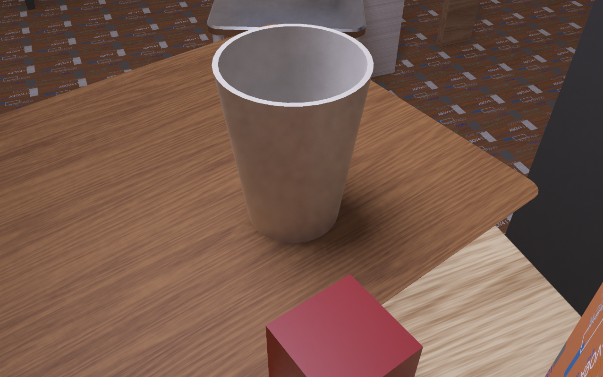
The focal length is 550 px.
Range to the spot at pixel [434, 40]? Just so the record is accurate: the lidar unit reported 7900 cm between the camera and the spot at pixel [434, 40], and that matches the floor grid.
It looks closer to 240.1 cm, so I'd double-check that 7900 cm.

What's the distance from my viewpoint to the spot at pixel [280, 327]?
~23.3 cm.

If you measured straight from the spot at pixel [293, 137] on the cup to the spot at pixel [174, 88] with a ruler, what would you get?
~22.2 cm.

